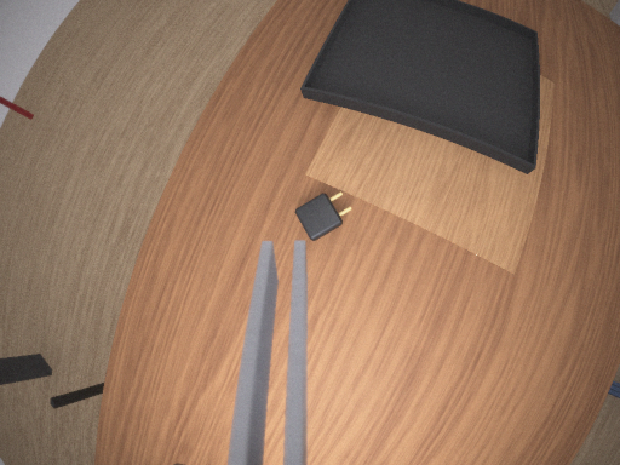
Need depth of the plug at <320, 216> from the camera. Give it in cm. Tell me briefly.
30.4 cm.
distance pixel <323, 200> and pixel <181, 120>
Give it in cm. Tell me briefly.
Approximately 135.5 cm.
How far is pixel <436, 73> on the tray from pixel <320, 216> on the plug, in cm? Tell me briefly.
About 24.3 cm, straight-line.
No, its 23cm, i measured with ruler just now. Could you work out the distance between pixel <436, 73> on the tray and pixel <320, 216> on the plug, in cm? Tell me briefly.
You said it's 23 cm.
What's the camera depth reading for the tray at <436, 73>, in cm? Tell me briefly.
Depth: 30.1 cm.
